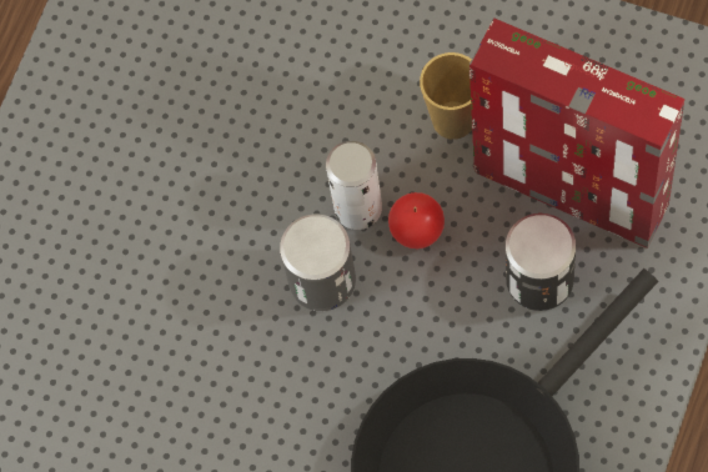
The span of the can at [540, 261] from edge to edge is 0.2 feet.
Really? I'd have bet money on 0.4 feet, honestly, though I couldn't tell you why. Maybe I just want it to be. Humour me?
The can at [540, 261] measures 0.2 feet across.
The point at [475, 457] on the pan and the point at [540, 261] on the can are 0.7 feet apart.
